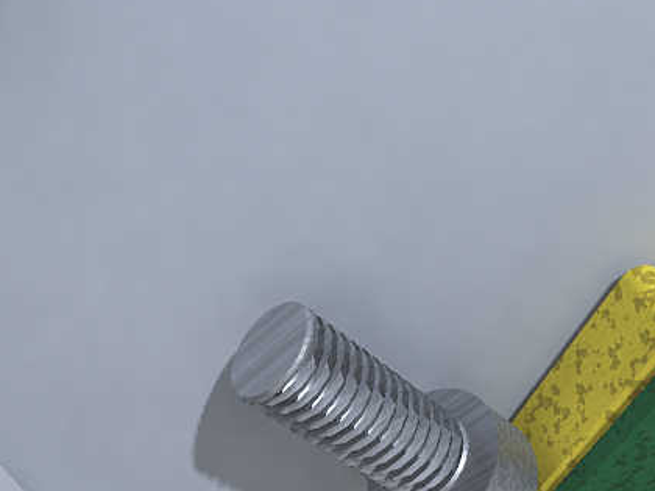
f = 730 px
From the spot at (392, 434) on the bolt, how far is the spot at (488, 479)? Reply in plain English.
A string stretched from the spot at (392, 434) on the bolt to the spot at (488, 479) would measure 2.1 centimetres.
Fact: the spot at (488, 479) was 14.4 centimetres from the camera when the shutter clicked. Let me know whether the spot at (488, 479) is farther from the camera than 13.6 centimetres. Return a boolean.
True
